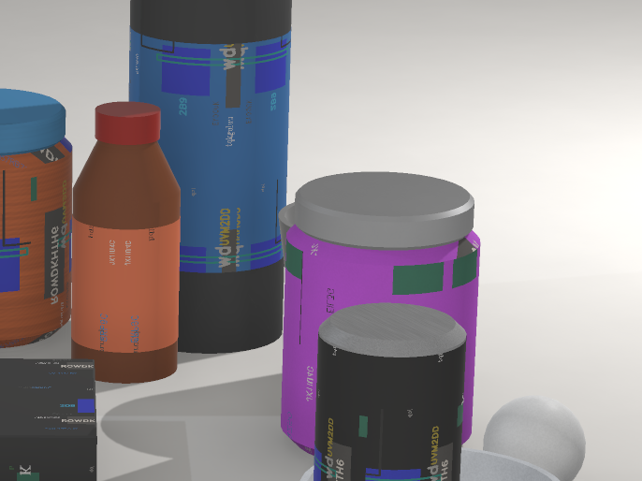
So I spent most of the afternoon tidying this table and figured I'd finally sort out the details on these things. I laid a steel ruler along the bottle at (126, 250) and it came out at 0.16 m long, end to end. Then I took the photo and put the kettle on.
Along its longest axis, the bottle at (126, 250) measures 0.16 m.
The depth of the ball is 1.76 m.
